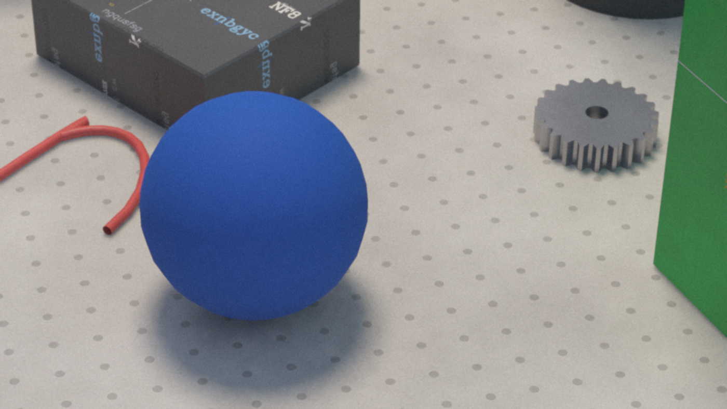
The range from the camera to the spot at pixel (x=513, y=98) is 71 centimetres.
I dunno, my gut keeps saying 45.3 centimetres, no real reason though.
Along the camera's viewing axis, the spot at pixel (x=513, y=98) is 71 centimetres out.
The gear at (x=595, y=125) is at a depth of 68 centimetres.
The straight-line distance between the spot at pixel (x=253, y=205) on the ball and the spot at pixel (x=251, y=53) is 11.6 centimetres.
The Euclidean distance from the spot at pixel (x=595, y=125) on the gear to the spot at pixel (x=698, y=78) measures 9.8 centimetres.
